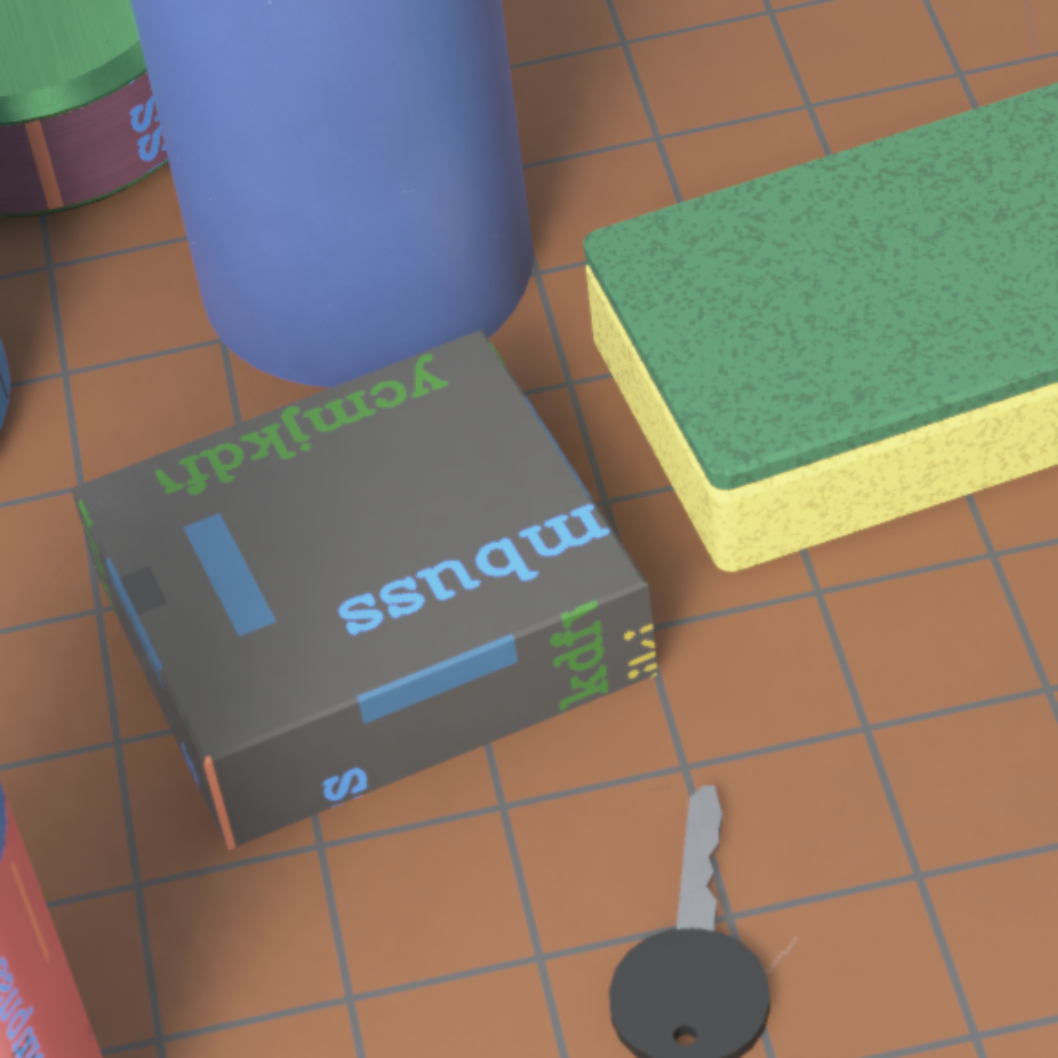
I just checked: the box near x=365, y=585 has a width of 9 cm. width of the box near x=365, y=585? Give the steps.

Physical span ≈ 9.0 cm (as stated)
Answer: 9.0 cm
